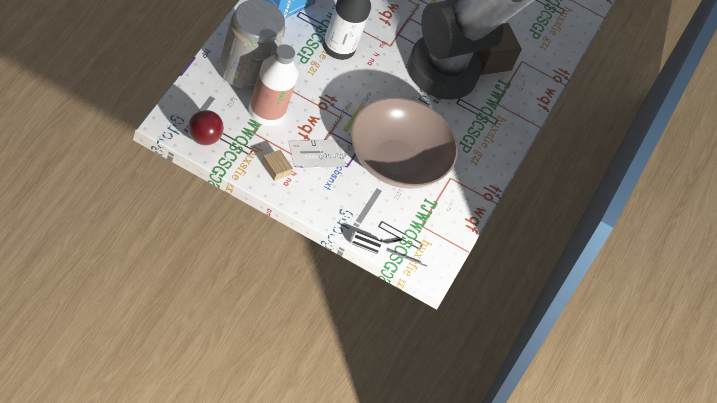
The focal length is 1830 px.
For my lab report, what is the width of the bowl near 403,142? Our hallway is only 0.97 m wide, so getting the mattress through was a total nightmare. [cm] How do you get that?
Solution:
Depth ≈ 298.4 cm
Edge pixels: (352, 143), (457, 143)
Size in pixels = 457 - 352 = 105 px
Real size = depth · size in pixels / focal length = 298.4 · 105 / 1830 = 17.1 cm
